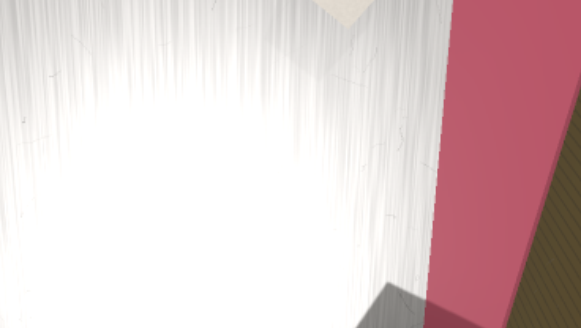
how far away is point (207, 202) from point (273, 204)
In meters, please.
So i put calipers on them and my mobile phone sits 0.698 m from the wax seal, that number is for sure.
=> 0.02
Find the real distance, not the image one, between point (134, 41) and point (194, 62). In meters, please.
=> 0.018
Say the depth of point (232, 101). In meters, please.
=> 0.292
